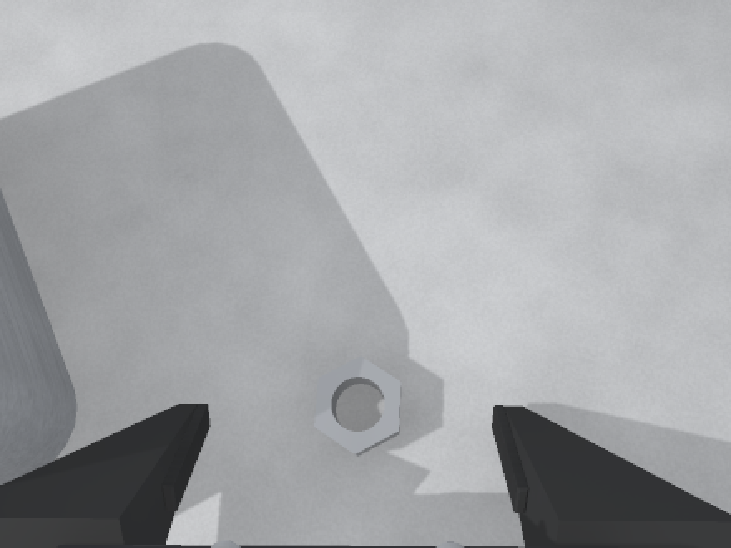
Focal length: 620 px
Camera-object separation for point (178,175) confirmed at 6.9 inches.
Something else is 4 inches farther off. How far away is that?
10.9 inches
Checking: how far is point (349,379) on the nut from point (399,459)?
~0.9 inches
